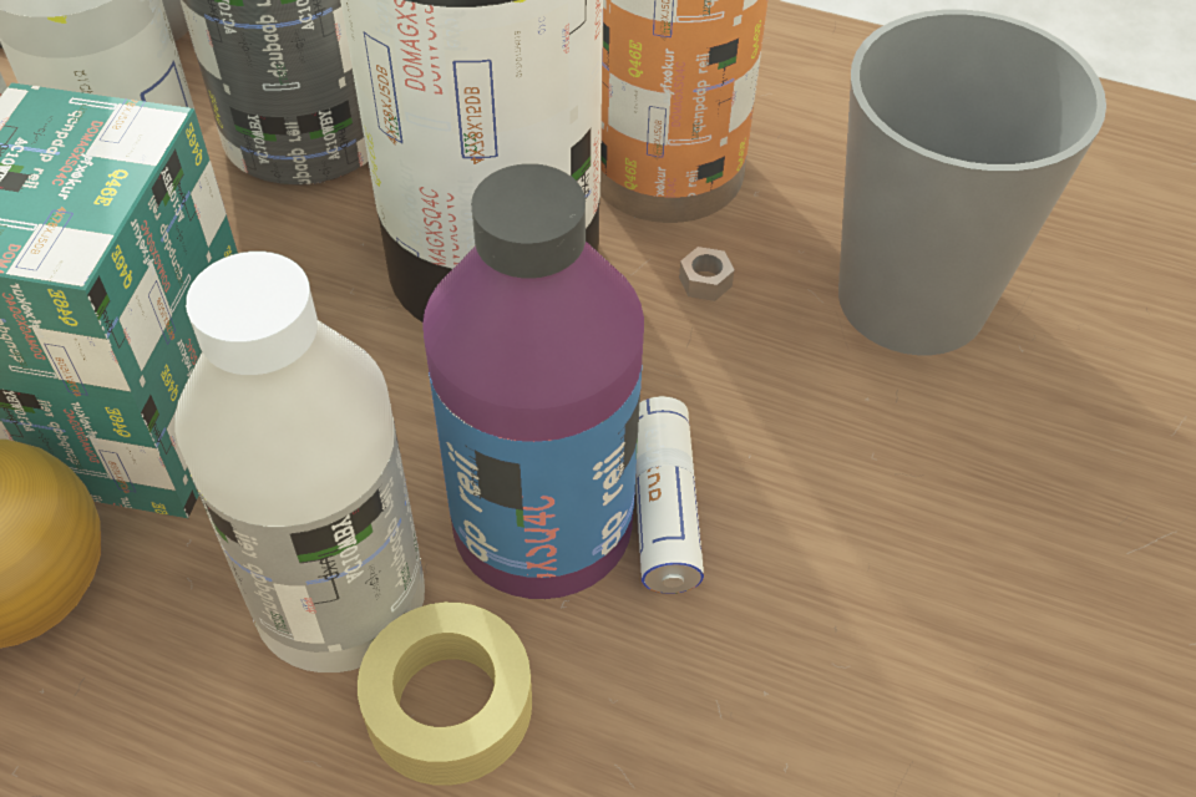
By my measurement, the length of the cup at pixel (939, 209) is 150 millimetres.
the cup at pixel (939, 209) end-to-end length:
150 millimetres.
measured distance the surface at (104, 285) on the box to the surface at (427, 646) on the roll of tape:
177 millimetres.
